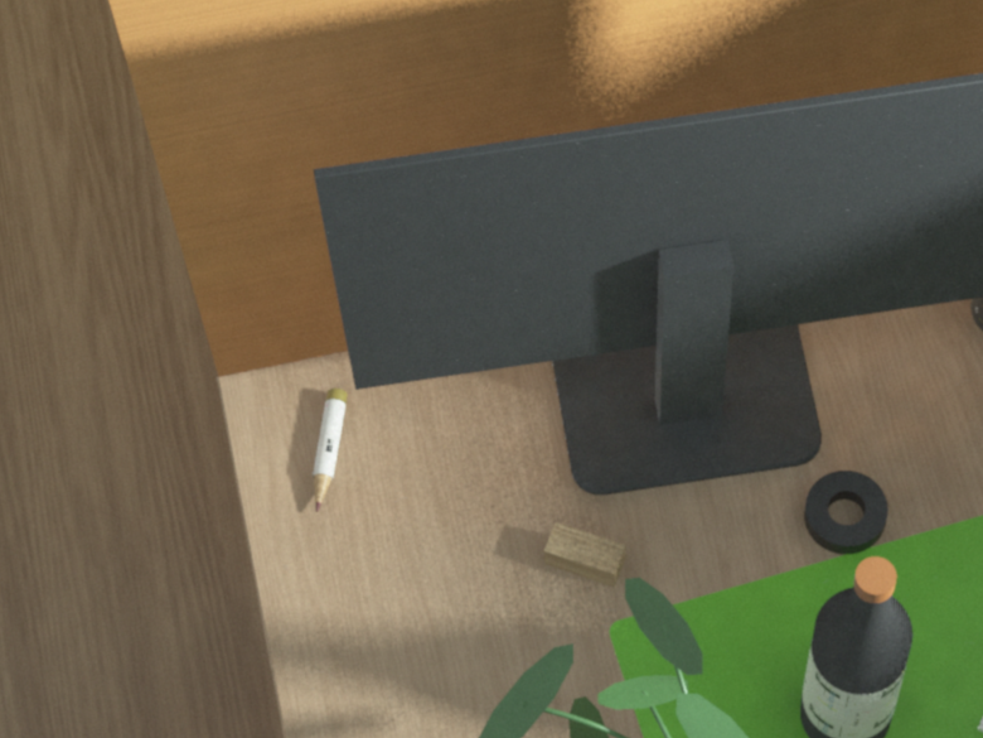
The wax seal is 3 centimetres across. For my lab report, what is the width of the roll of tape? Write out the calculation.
Distance ≈ 236.6 cm
Endpoints: (804, 512), (887, 512)
Span in the image = 887 - 804 = 83 px
Focal length ≈ 2780 px
Actual span = distance * span in the image / focal length = 236.6 * 83 / 2780 = 7.1 cm
